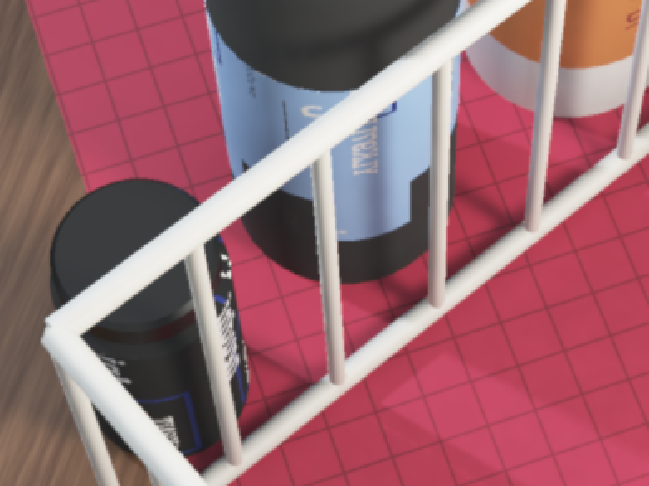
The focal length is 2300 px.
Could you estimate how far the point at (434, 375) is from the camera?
88.4 centimetres

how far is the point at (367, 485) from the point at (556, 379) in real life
8.4 centimetres

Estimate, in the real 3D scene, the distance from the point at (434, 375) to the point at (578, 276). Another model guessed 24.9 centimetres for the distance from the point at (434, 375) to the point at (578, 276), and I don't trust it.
7.1 centimetres

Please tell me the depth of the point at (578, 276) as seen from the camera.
89.9 centimetres

